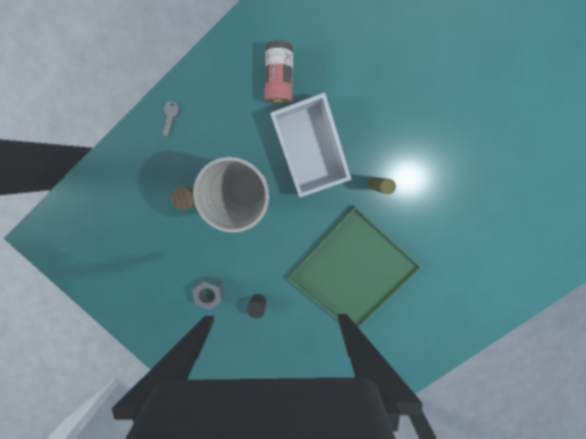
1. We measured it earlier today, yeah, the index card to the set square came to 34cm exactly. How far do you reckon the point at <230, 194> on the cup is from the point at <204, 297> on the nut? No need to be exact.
16cm
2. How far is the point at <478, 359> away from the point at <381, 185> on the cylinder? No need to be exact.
175cm
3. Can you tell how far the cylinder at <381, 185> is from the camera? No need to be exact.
30cm
